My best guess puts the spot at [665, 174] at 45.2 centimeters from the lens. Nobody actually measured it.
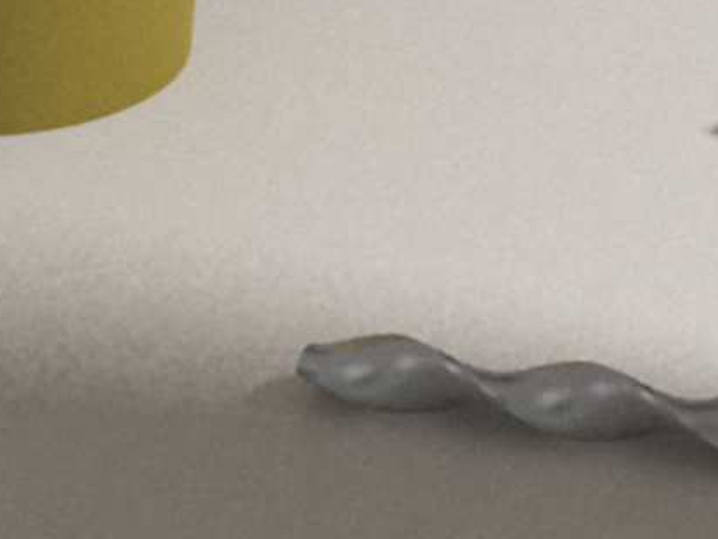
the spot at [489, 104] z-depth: 54.5 centimeters
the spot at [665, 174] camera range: 52.5 centimeters
